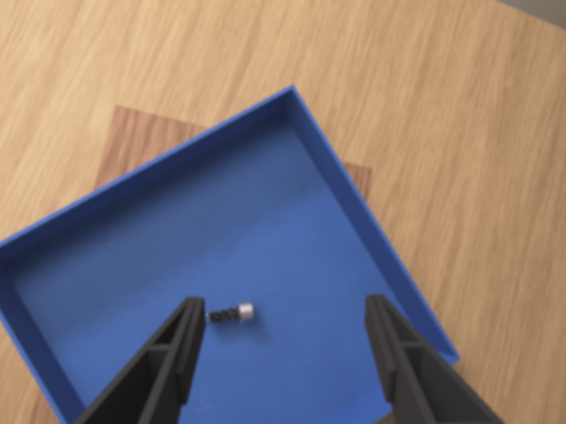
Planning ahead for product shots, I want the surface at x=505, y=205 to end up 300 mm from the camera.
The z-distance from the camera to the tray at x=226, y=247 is 361 mm.
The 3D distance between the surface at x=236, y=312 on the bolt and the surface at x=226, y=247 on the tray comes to 48 mm.
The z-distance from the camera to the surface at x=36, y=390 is 331 mm.
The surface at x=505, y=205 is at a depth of 410 mm.
